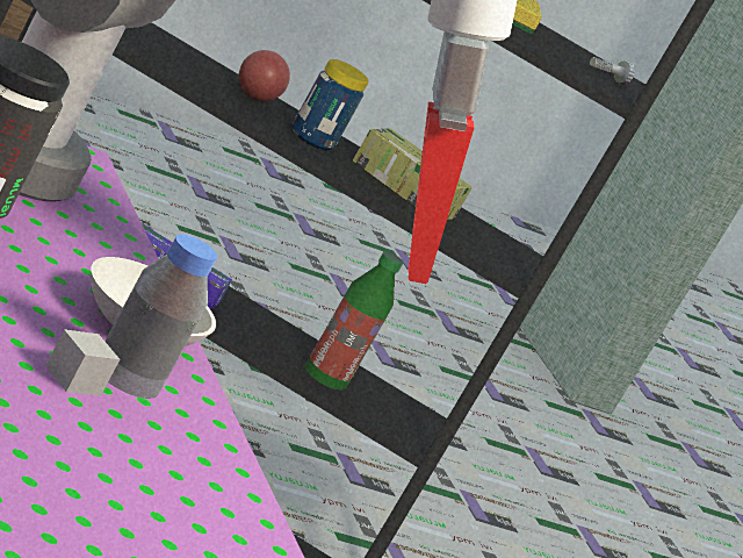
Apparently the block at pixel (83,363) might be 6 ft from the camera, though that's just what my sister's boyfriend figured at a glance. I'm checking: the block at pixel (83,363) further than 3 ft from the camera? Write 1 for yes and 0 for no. 1
